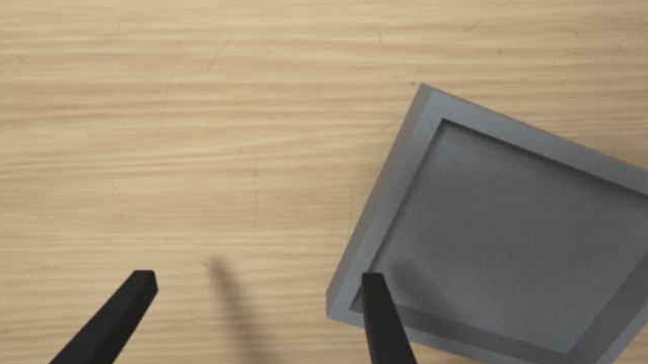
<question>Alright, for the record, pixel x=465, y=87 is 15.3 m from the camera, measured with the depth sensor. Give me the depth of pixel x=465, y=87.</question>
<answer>About 15.3cm, going by the photo. Is 15.3 m a typo?</answer>
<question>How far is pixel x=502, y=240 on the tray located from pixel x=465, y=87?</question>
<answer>7cm</answer>
